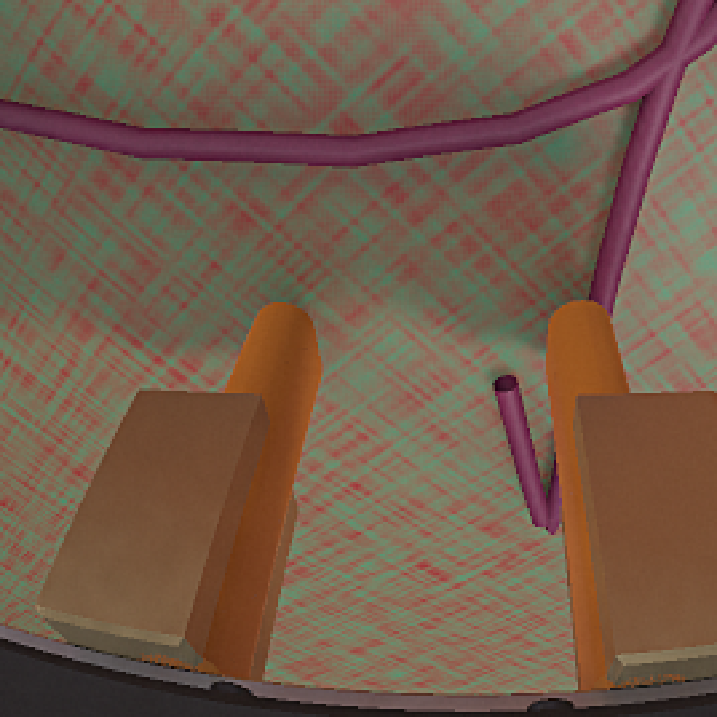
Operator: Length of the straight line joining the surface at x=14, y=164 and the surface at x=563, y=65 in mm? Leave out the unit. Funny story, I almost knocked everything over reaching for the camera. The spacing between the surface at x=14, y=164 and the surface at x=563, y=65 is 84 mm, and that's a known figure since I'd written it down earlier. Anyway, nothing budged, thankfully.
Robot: 84
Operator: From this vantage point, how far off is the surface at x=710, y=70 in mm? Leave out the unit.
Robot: 70
